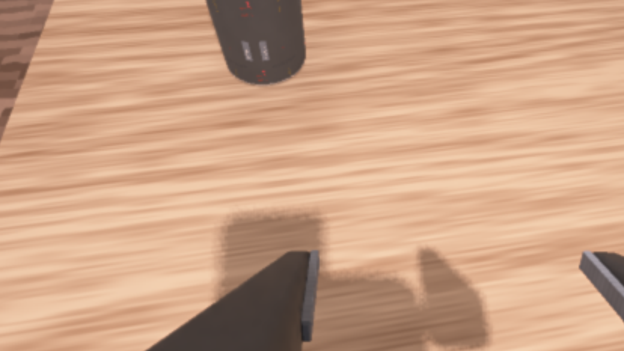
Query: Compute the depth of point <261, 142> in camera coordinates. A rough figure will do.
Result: 13 inches
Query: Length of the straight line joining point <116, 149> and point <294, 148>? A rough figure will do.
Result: 6 inches
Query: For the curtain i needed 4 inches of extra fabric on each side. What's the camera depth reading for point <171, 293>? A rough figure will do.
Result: 11 inches
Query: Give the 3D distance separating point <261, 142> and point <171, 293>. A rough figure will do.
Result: 5 inches
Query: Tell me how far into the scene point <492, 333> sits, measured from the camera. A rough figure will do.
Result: 10 inches
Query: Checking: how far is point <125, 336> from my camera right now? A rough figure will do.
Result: 10 inches
